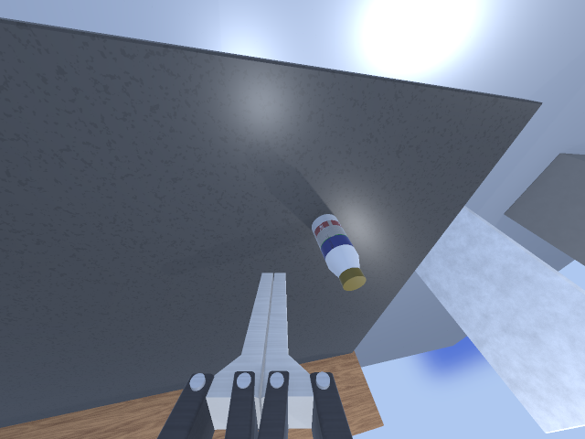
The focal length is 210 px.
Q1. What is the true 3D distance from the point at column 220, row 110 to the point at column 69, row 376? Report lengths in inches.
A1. 26.2

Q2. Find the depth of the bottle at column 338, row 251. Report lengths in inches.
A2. 10.8

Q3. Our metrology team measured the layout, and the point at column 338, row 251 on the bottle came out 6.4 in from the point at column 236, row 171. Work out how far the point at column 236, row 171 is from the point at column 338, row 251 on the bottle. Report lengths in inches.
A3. 6.4

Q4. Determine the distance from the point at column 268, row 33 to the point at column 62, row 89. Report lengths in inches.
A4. 34

